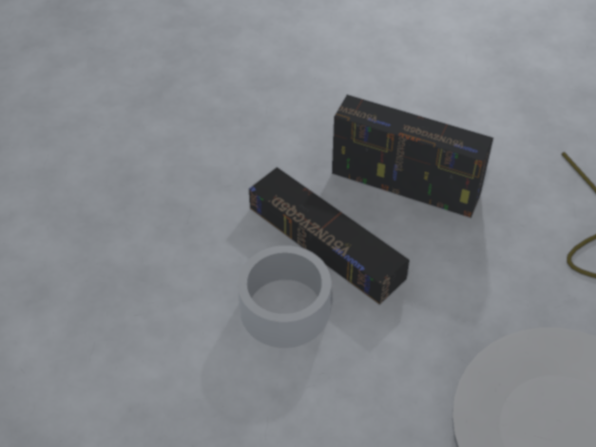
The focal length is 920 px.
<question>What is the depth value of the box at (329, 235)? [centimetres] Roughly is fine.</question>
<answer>99 cm.</answer>
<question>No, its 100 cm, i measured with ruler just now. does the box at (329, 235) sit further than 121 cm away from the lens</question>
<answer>Nope.</answer>
